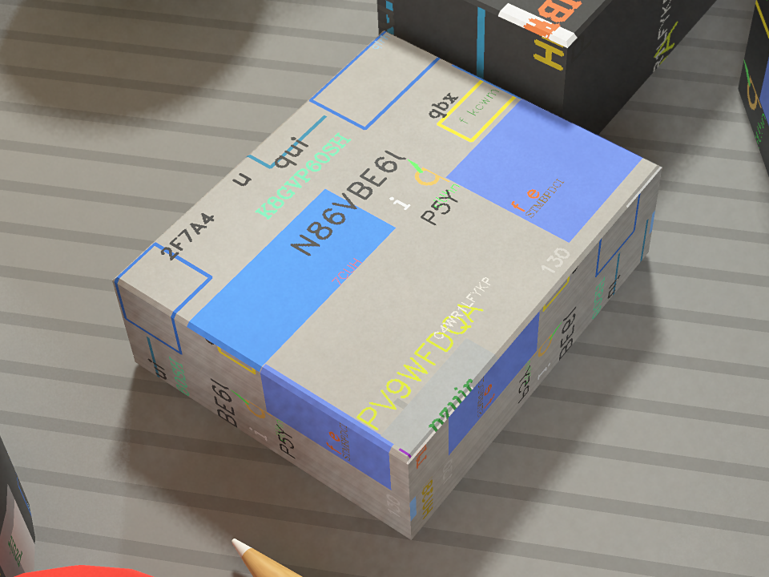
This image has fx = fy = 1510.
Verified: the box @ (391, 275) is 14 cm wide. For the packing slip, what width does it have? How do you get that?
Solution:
Real span ≈ 14.0 cm, as given
No estimate is needed, so the answer is 14.0 cm.
